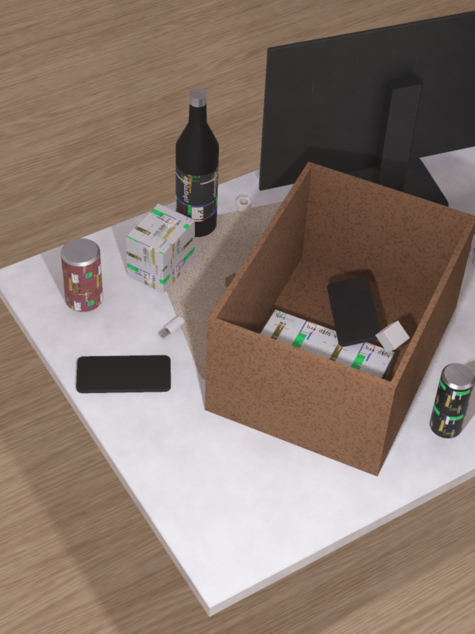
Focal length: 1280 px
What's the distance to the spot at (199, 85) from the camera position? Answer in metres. 3.65
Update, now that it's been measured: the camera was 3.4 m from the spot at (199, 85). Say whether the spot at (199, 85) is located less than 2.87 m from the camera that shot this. No.
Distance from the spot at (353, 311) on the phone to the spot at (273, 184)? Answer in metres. 0.31
